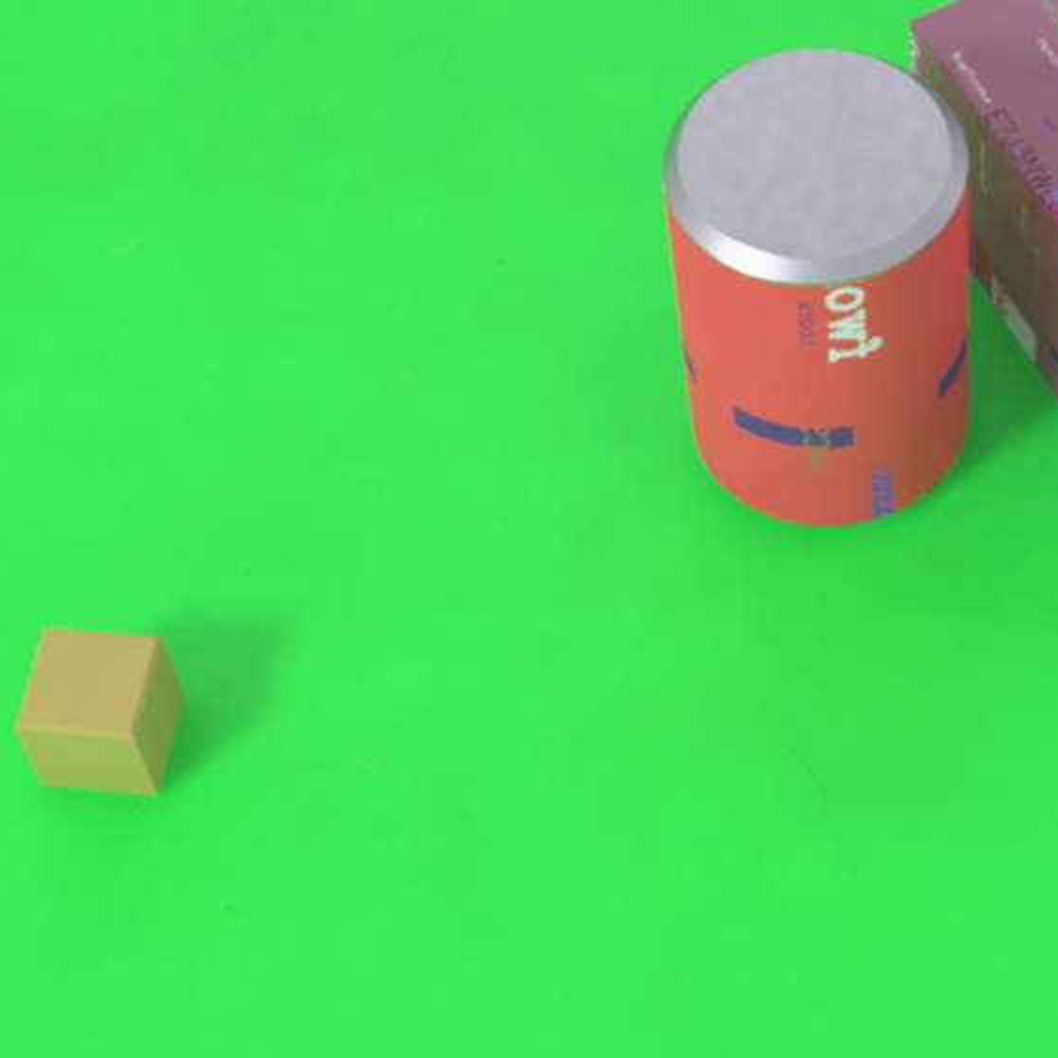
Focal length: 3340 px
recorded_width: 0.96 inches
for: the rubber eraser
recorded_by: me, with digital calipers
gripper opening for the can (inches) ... 2.8
